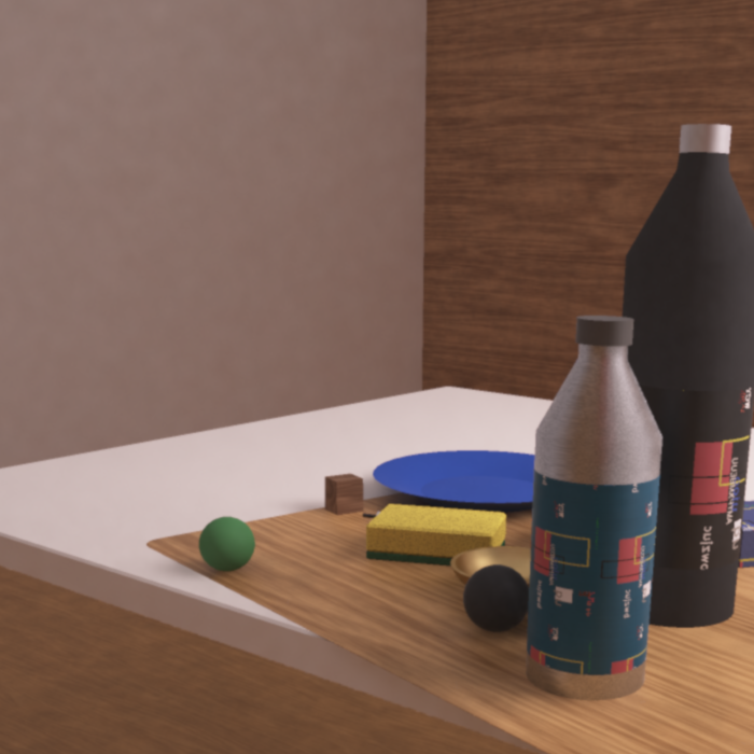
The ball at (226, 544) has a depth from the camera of 761 mm.
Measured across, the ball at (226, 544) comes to 38 mm.
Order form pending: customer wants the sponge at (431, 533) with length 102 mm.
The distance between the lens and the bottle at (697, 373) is 655 mm.
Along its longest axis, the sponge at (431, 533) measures 106 mm.
